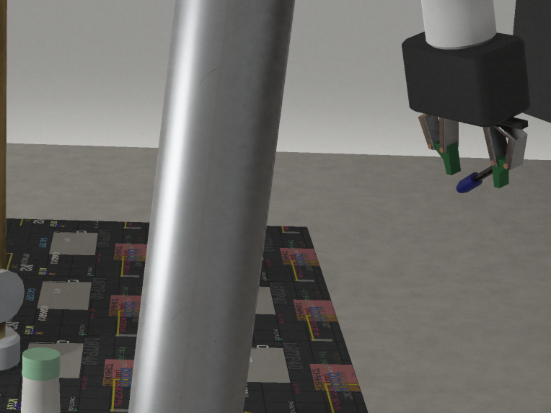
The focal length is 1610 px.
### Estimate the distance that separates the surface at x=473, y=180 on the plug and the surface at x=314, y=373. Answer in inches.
approx 22.7 inches

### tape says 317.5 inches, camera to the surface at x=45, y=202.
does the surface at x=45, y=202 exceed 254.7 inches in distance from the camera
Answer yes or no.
yes

